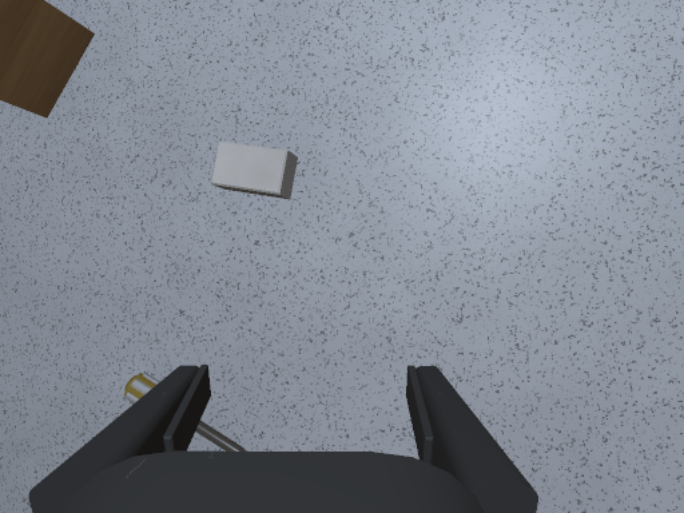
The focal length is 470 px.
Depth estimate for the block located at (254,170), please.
28.8 cm

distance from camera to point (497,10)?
27.6 cm

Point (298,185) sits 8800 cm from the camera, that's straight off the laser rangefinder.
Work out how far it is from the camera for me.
8800 cm can't be right. It looks like about 30.2 cm.

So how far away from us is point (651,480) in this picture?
24.6 cm

